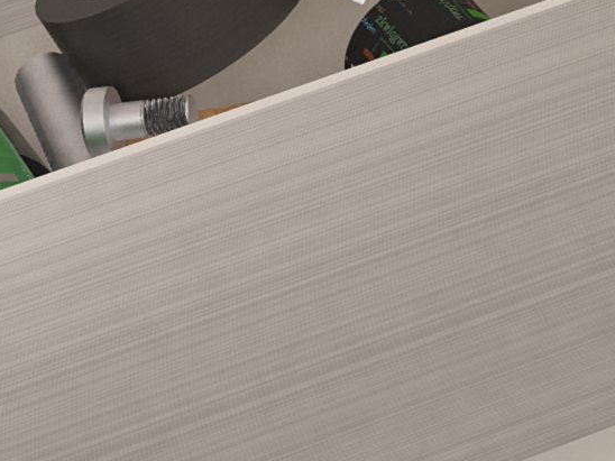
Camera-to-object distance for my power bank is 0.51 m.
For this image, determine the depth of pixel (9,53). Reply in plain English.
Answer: Roughly 2.3 m from the viewpoint.
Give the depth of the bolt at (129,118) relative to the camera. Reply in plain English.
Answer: It's 2.03 m away.
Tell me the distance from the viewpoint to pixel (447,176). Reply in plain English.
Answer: Pixel (447,176) sits about 1.94 m away.
